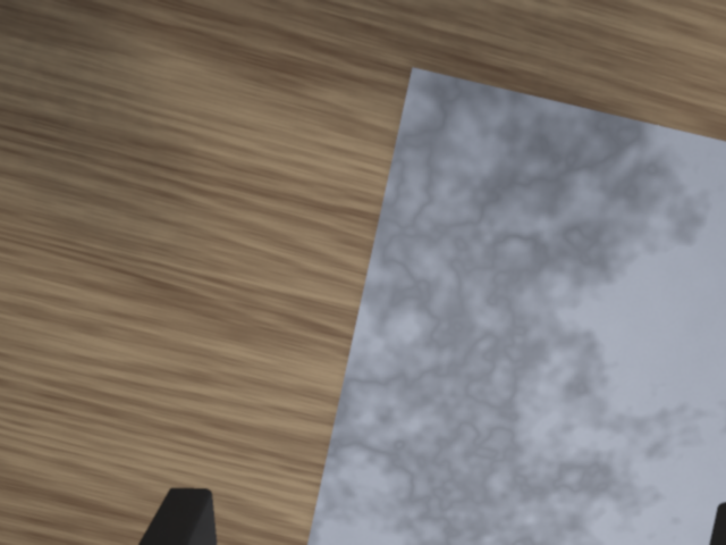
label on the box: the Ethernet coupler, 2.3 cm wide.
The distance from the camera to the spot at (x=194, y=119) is 13.7 cm.
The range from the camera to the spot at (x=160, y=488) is 16.7 cm.
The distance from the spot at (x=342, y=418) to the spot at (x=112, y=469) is 6.3 cm.
